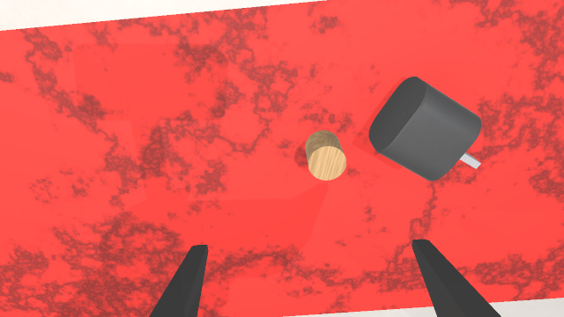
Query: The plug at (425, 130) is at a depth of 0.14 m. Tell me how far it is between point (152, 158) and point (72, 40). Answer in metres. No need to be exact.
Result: 0.06
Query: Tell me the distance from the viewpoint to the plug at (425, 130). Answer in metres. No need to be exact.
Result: 0.14
